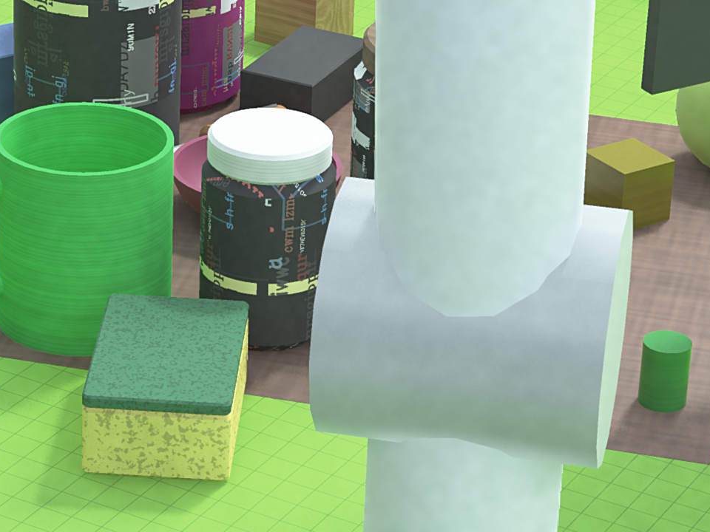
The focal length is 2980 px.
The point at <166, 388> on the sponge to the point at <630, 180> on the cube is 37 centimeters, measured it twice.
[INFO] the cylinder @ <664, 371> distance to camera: 147 centimeters
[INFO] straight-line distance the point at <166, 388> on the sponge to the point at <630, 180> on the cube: 37 centimeters
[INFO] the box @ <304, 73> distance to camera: 178 centimeters
